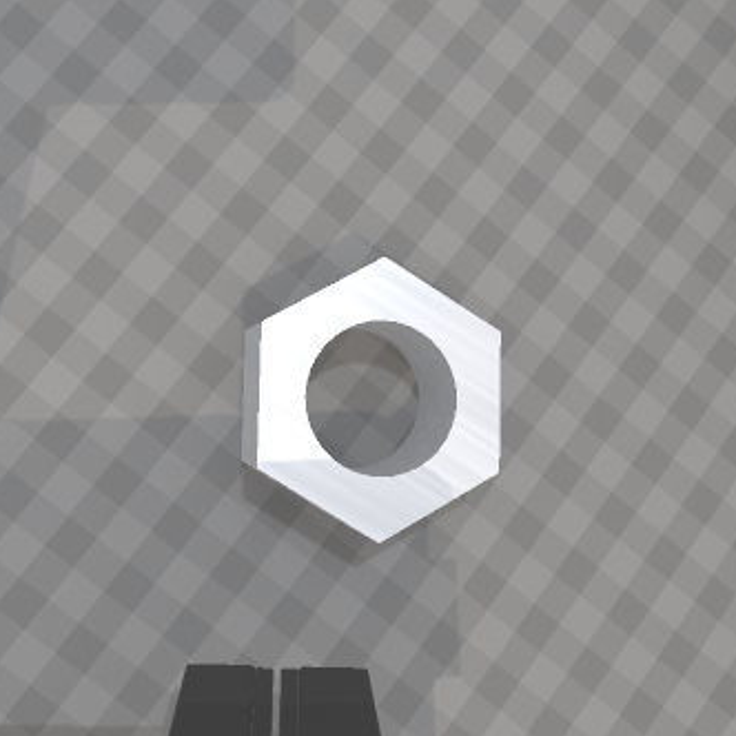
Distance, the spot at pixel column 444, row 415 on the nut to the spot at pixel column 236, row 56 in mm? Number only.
60
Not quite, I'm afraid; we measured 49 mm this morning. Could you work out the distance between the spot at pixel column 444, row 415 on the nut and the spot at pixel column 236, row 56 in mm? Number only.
49
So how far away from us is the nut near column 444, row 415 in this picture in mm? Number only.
112
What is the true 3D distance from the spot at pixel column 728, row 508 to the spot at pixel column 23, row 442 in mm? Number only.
86
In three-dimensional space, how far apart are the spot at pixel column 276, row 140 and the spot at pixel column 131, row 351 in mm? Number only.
30
